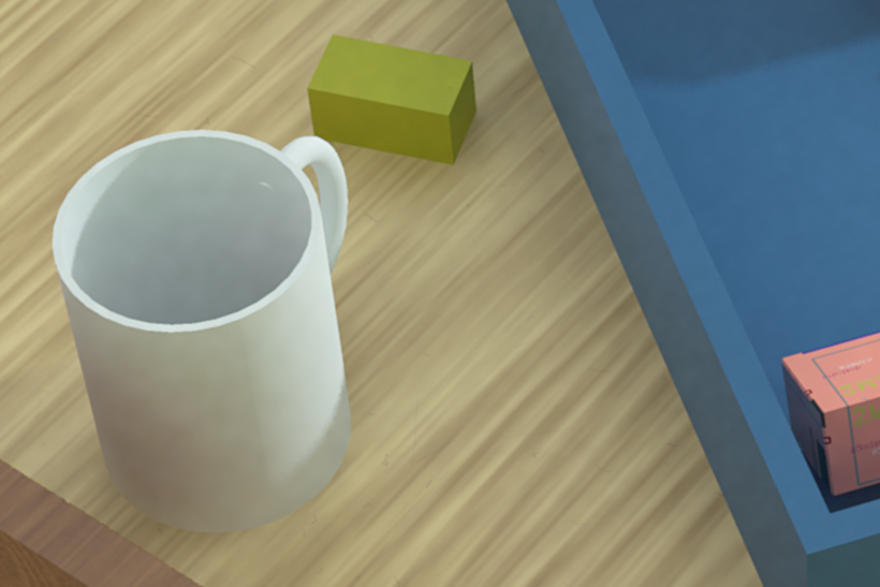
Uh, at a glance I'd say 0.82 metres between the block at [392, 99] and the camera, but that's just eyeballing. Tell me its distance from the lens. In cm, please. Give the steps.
Physical size ≈ 4.1 cm
Edges: (382, 150), (401, 47)
Size in pixels = √((401 − 382)² + (150 − 47)²) = 105 px
Focal length ≈ 3270 px
Depth = focal length × physical size / size in pixels = 3270 × 4.1 / 105 = 127.7 cm
